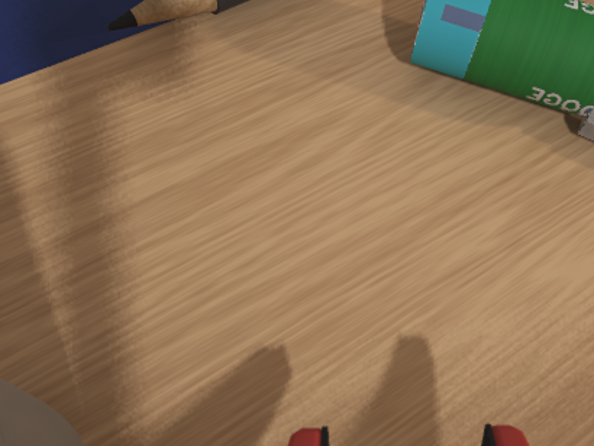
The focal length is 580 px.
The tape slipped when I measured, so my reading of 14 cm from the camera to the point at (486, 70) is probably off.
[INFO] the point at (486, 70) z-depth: 18.3 cm.
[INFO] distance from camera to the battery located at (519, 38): 17.4 cm.
